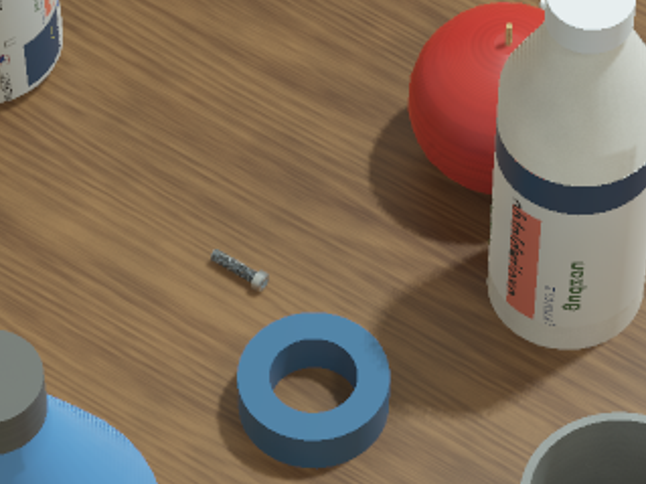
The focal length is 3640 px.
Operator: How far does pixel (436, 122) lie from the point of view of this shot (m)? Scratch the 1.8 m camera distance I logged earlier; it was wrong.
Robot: 1.34
